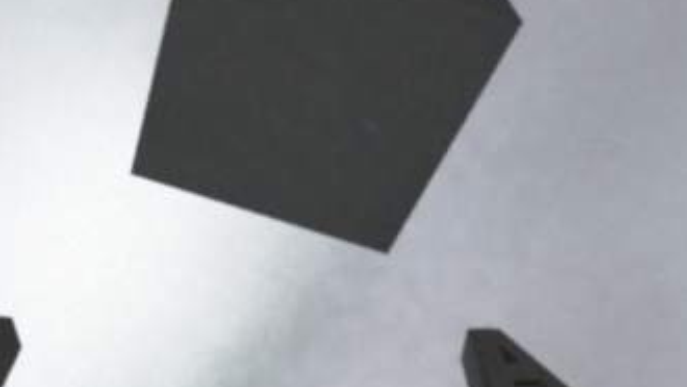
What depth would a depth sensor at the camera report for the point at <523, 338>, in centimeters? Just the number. 26.1
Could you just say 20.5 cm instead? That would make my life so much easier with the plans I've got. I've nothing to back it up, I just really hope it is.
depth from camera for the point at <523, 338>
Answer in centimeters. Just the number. 26.1
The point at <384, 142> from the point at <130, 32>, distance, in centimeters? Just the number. 8.2
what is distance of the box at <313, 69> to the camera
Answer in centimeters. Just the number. 16.5
